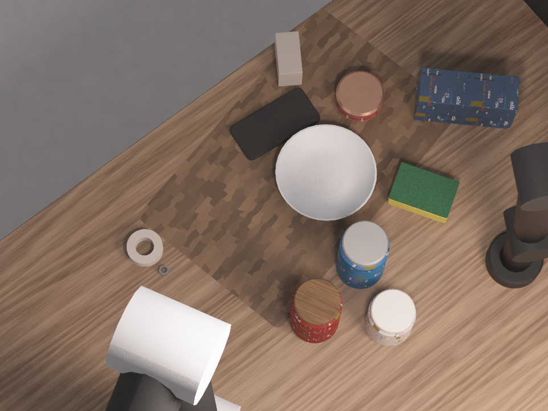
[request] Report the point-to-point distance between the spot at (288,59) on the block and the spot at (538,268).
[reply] About 56 centimetres.
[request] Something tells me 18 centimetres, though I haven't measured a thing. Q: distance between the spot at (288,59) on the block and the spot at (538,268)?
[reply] About 56 centimetres.
